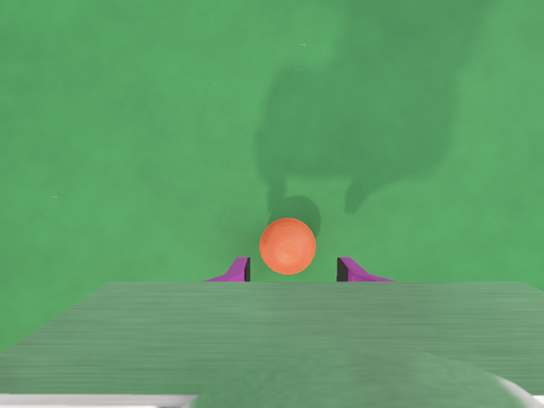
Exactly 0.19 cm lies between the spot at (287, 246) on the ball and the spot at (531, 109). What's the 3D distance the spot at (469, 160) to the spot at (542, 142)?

0.05 metres

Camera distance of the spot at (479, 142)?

0.188 metres

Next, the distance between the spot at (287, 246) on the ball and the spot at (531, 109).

Roughly 0.189 metres. The 0.19 cm figure must have the wrong number or unit.

